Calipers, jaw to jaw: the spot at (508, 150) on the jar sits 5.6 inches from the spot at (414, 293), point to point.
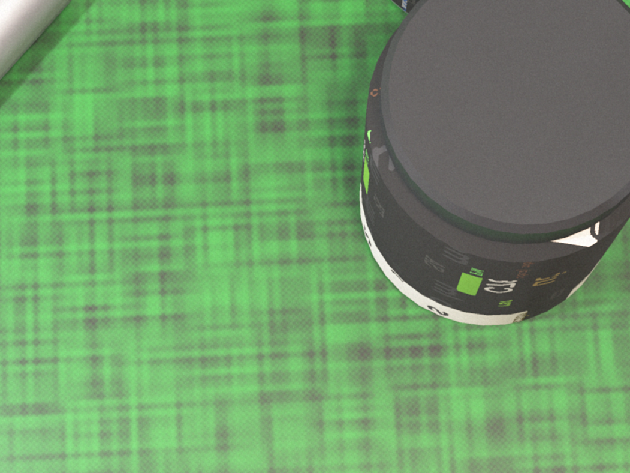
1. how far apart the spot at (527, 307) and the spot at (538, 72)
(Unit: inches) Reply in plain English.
Between the spot at (527, 307) and the spot at (538, 72), the distance is 5.4 inches.
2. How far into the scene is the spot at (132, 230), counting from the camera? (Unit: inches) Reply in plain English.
Measured from the camera, the spot at (132, 230) is 30.2 inches away.
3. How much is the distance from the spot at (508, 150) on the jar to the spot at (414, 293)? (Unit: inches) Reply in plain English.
Taking depth into account, the spot at (508, 150) on the jar and the spot at (414, 293) are 5.6 inches apart.
